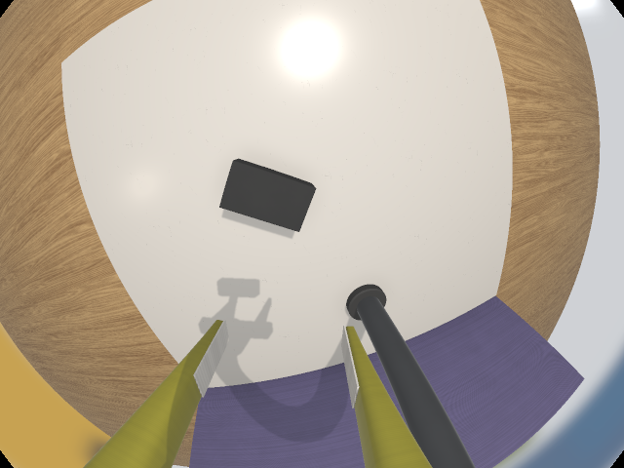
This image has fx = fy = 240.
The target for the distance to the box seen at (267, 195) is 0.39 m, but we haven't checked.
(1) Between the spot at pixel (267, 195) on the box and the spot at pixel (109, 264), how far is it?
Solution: I get 1.355 m.
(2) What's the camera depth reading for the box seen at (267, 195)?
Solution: It's 0.34 m away.
